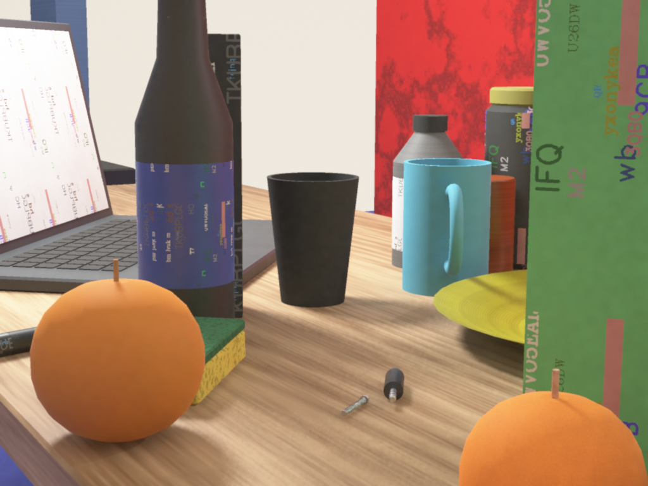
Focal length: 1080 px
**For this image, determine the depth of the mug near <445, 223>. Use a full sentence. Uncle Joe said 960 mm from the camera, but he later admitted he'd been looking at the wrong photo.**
In camera coordinates, the mug near <445, 223> has a depth of 809 mm.

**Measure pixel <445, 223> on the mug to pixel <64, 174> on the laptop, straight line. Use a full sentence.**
As the crow flies, pixel <445, 223> on the mug to pixel <64, 174> on the laptop is 436 mm.

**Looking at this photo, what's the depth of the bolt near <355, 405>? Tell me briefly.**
The depth of the bolt near <355, 405> is 551 mm.

